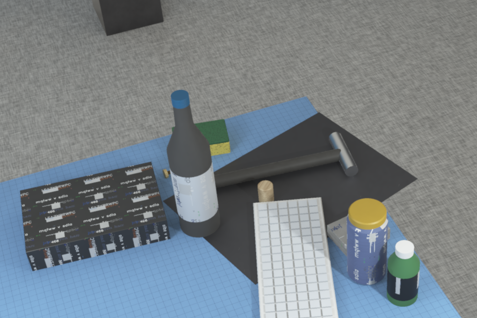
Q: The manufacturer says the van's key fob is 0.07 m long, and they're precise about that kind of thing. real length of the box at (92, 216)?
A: around 0.25 m
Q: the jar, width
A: around 0.07 m
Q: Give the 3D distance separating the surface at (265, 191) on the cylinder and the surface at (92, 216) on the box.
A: around 0.32 m
